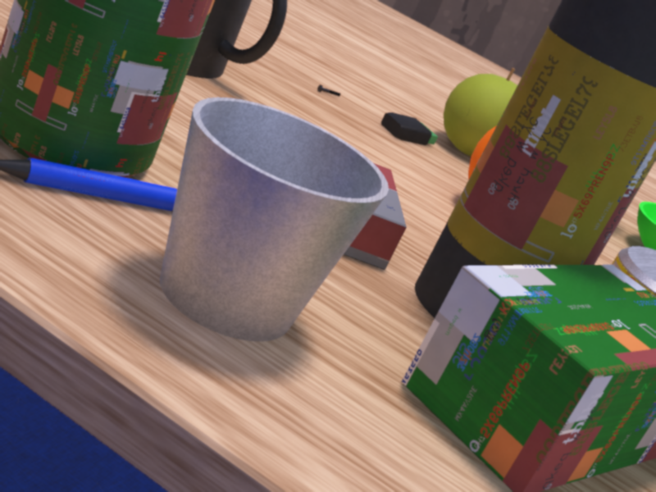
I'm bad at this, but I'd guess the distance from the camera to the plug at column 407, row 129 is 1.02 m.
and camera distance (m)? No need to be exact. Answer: ~0.78 m
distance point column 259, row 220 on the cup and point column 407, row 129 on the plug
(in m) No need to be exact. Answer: ~0.4 m
